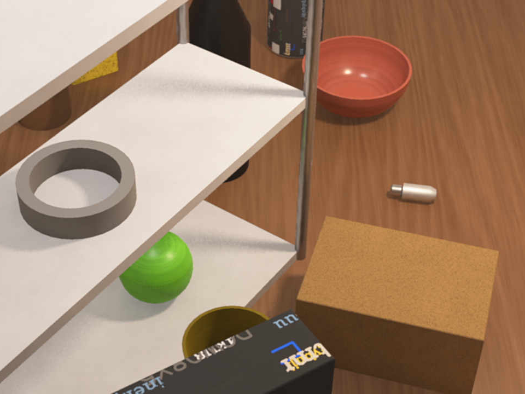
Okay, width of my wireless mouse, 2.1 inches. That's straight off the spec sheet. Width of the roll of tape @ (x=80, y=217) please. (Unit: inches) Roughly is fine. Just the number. 4
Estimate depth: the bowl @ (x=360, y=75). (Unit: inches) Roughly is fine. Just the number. 55
